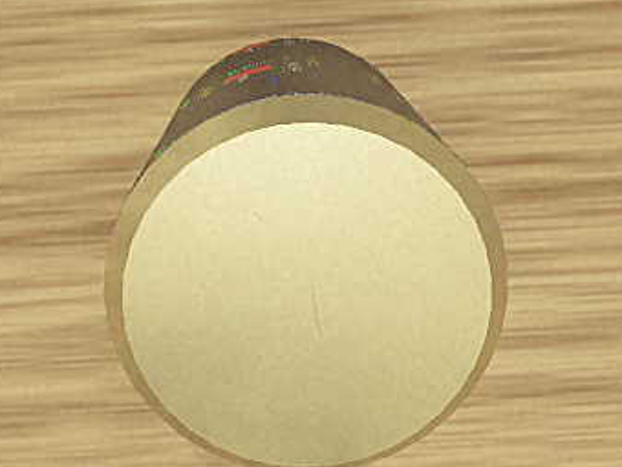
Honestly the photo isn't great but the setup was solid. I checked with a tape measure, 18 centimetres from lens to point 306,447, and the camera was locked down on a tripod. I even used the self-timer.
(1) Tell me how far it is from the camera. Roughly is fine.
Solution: 18 centimetres
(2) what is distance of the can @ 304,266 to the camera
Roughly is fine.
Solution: 17 centimetres
